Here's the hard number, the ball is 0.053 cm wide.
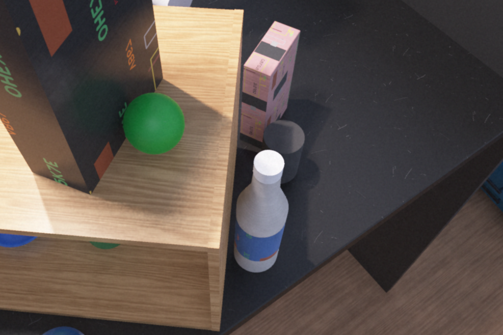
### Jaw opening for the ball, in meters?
Roughly 0.053 meters. The 0.053 cm figure must have the wrong number or unit.

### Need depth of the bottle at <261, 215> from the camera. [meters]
0.573 meters.

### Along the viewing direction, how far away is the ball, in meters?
0.437 meters.

